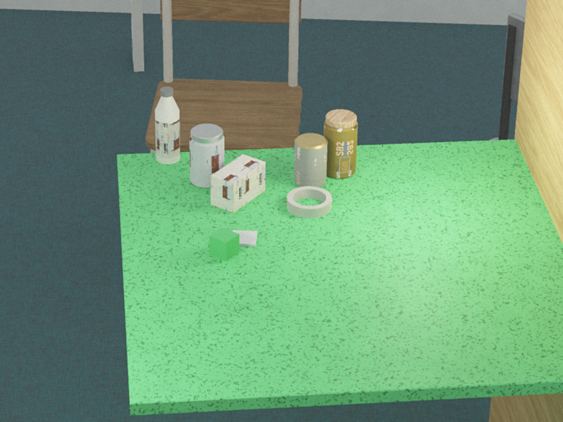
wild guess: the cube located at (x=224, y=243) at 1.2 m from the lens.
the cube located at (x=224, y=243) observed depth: 3.8 m
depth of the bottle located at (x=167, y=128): 4.14 m
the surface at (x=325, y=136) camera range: 4.1 m
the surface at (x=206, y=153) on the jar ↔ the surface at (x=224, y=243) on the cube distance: 0.31 m
